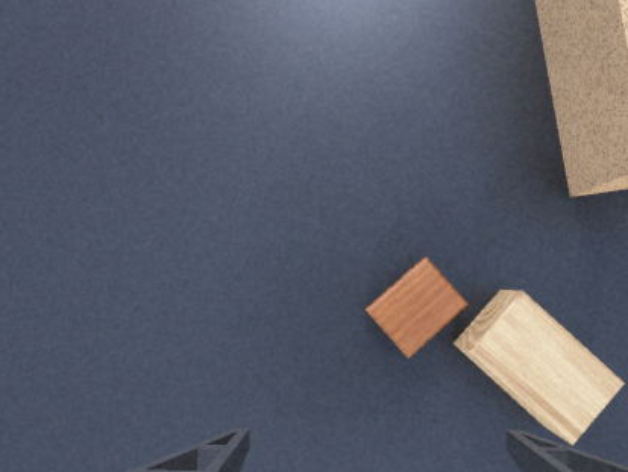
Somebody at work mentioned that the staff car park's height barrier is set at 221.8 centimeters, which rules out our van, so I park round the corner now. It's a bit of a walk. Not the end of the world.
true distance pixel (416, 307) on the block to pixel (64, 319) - 15.2 centimeters
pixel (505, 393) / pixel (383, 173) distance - 11.3 centimeters
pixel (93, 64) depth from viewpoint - 24.6 centimeters
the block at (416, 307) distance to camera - 21.4 centimeters
